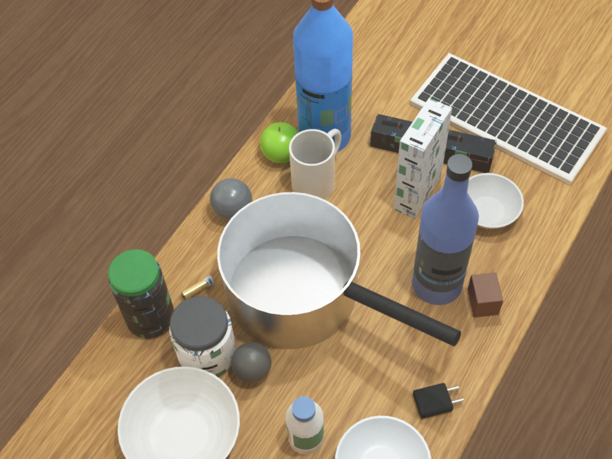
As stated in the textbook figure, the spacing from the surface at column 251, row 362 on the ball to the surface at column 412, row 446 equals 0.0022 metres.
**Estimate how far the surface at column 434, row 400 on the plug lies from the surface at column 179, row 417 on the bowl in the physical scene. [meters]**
~0.35 metres

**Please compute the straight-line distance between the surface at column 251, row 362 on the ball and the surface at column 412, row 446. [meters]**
0.0022 metres can't be right. It looks like about 0.25 metres.

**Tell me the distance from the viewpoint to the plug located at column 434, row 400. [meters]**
Around 1.27 metres.

